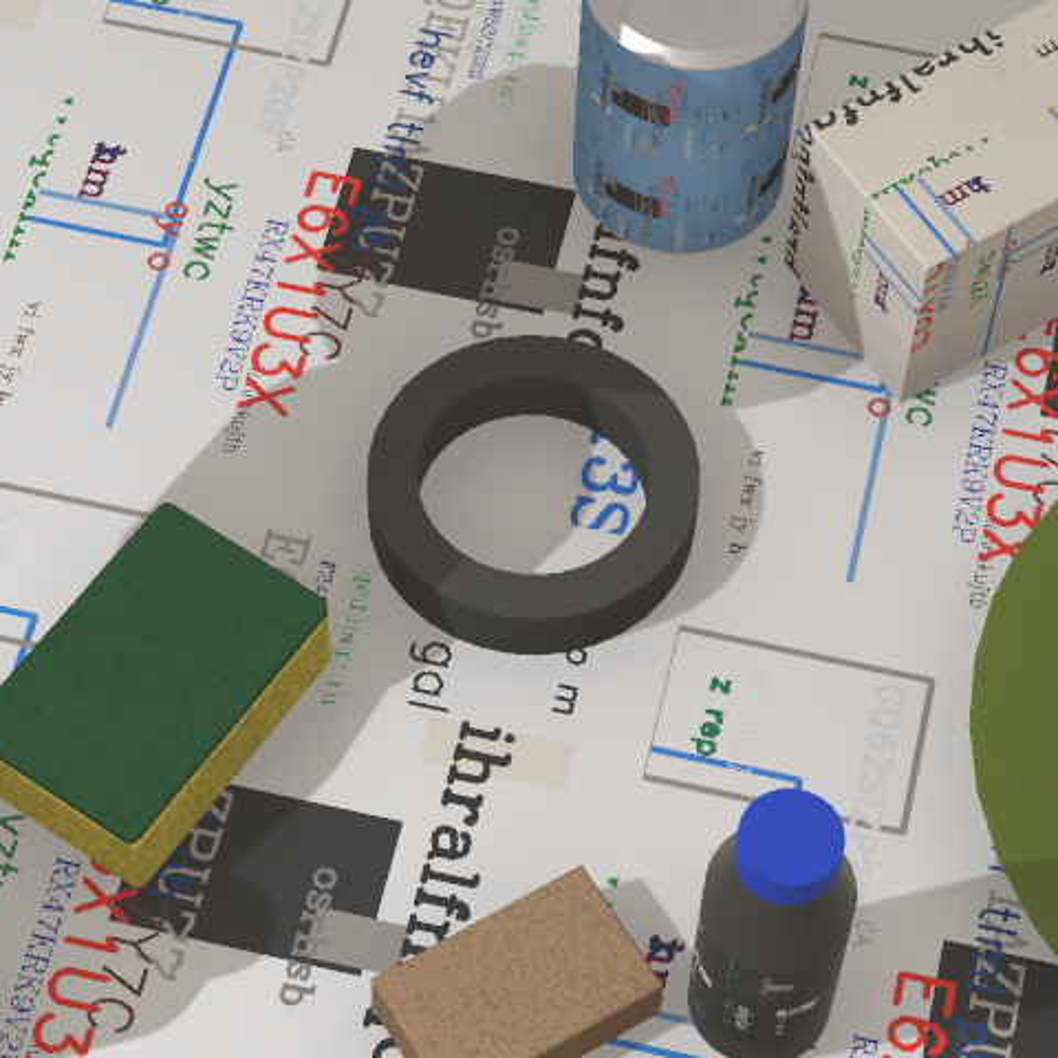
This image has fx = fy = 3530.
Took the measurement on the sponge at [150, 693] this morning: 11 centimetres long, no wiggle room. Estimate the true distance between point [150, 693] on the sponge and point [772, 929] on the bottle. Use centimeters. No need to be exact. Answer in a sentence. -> Taking depth into account, point [150, 693] on the sponge and point [772, 929] on the bottle are 22 centimetres apart.
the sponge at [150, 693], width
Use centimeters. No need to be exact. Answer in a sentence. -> The true width of the sponge at [150, 693] is 7 centimetres.
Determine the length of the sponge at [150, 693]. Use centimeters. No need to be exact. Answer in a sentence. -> The overall length of the sponge at [150, 693] works out to 11 centimetres.
